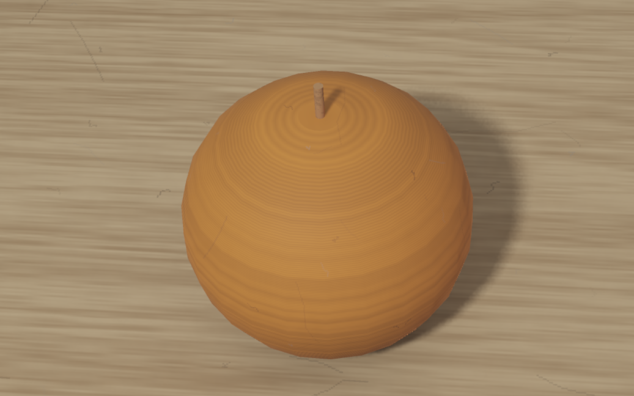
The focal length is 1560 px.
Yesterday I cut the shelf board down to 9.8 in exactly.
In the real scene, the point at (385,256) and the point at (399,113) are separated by 1.6 in, point to point.
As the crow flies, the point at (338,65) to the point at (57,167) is 4 in.
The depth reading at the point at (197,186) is 16.2 in.
